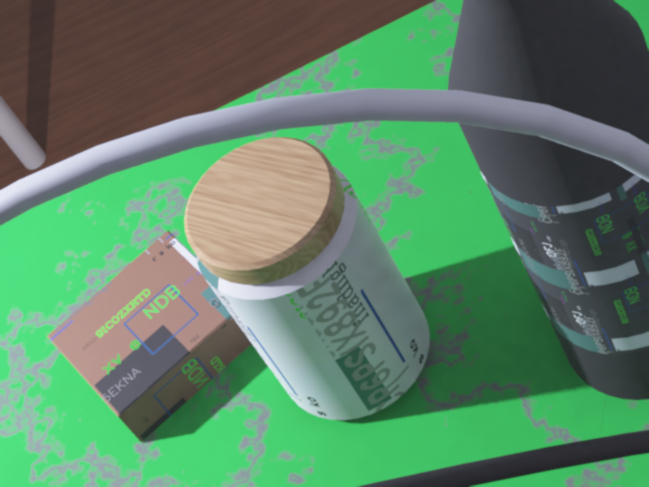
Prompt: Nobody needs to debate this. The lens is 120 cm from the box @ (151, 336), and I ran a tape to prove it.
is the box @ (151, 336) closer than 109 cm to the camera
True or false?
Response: false

